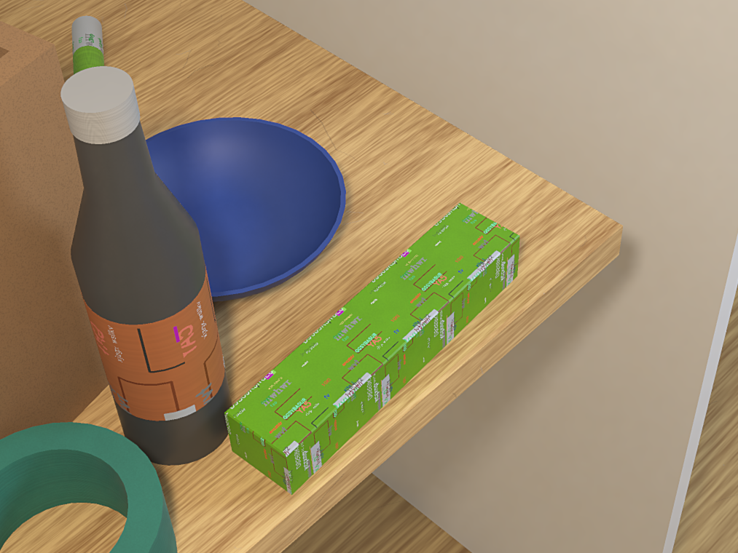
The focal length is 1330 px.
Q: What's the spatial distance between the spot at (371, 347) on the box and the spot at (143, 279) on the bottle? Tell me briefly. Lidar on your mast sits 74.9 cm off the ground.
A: It's about 15.2 cm.
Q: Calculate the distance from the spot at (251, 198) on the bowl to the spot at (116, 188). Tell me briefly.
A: That's roughly 26 cm.
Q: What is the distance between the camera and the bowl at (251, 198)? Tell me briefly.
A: The camera is 83.2 cm from the bowl at (251, 198).
